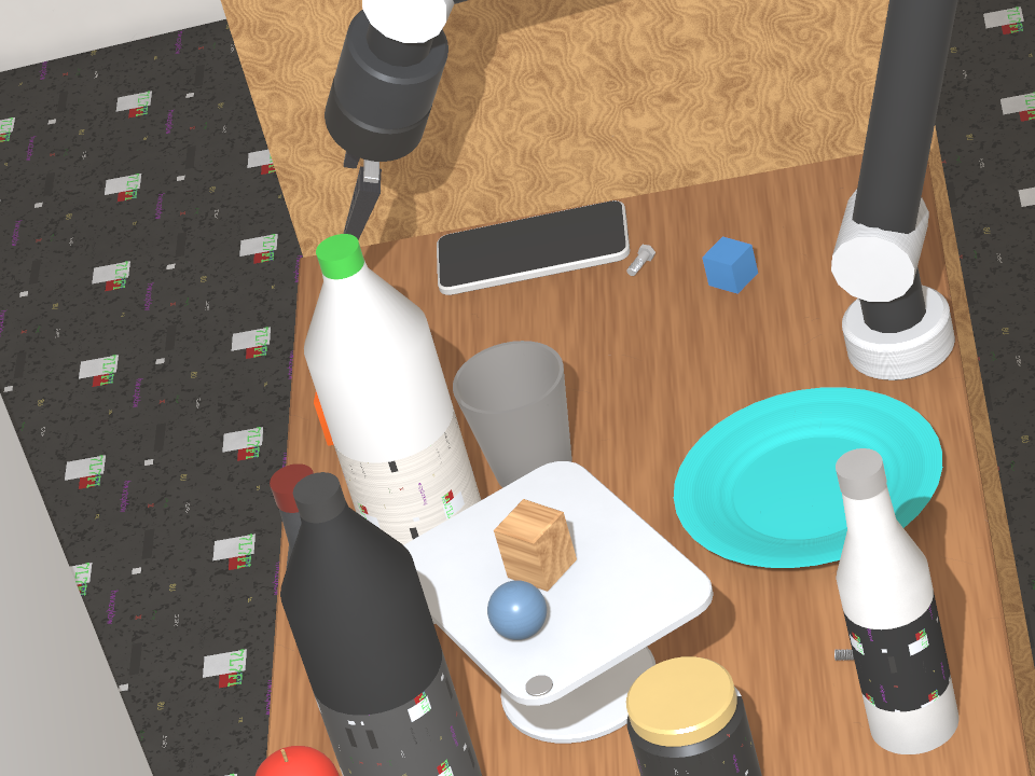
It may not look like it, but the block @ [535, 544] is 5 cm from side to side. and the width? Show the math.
Actual size ≈ 5.0 cm (your figure)
Answer: 5.0 cm
